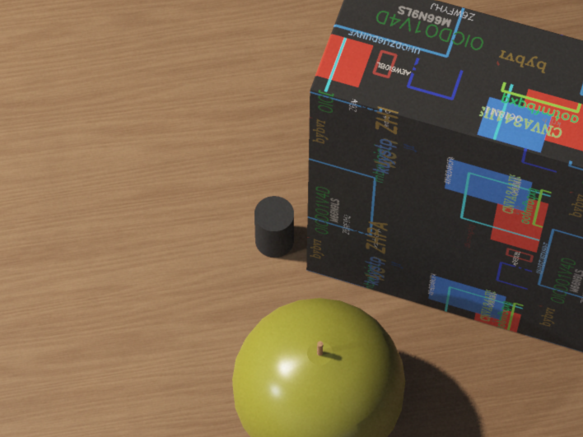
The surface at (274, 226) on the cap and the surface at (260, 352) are 87 mm apart.
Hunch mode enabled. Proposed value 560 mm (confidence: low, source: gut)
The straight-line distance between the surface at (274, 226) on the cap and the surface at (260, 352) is 87 mm.
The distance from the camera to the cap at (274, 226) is 965 mm.
